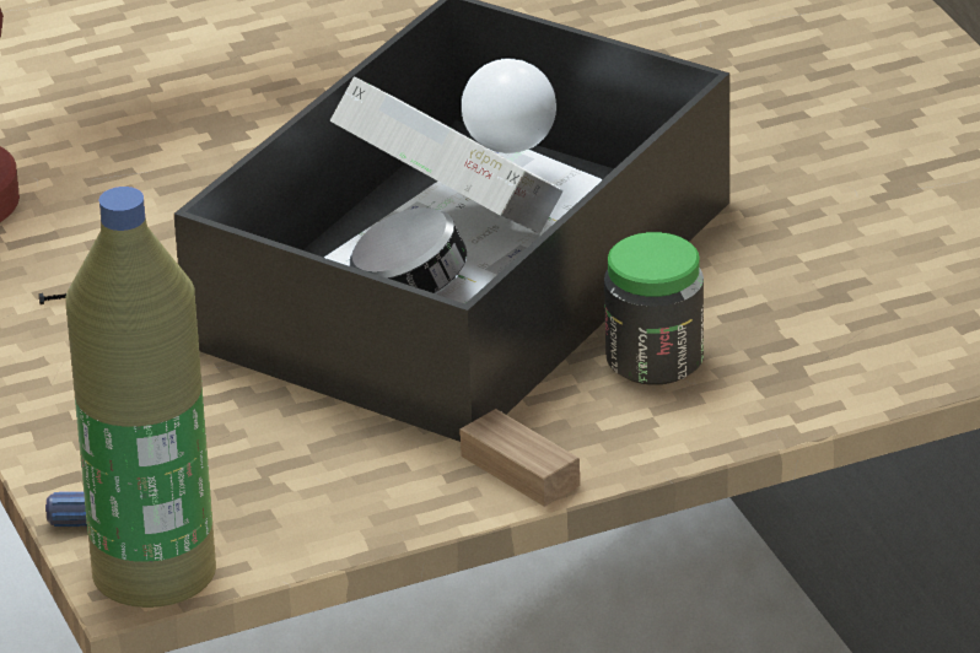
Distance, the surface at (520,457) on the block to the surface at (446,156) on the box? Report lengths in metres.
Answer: 0.27 m
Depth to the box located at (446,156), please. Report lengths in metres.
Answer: 3.33 m
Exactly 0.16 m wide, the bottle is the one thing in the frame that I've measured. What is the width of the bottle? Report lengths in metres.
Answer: 0.16 m
